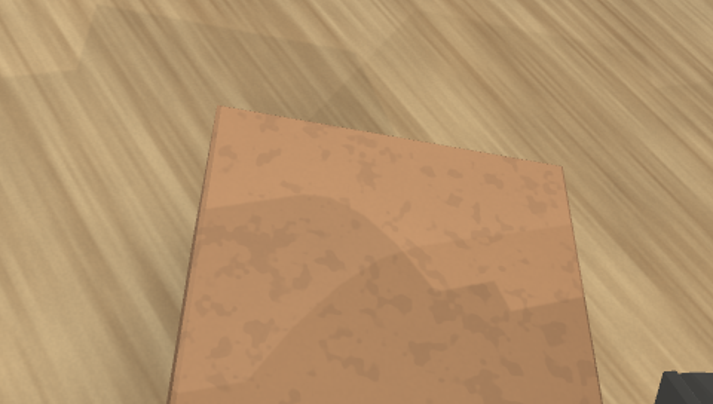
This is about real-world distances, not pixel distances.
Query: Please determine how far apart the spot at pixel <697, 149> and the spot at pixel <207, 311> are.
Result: Just about 17.3 centimetres.
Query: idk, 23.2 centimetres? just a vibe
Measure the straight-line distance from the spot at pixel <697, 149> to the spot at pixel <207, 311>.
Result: That's roughly 17.3 centimetres.
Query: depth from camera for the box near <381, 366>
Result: Maybe 12.4 centimetres.
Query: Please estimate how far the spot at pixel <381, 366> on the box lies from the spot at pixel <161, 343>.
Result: Roughly 6.1 centimetres in a straight line.
